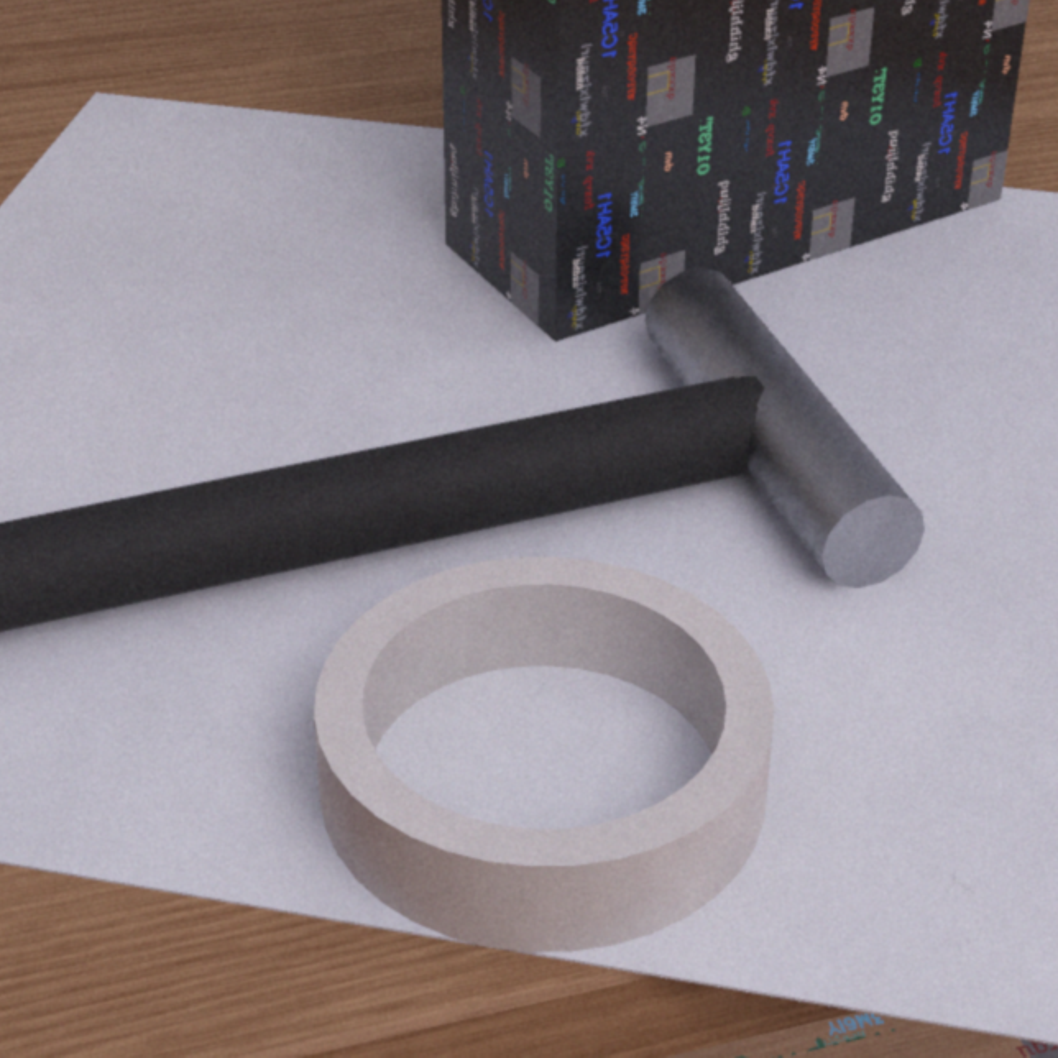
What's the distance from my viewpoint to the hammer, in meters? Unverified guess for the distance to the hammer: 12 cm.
0.525 metres.
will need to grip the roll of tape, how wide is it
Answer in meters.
0.091 metres.
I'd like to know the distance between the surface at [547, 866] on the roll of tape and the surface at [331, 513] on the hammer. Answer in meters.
0.127 metres.
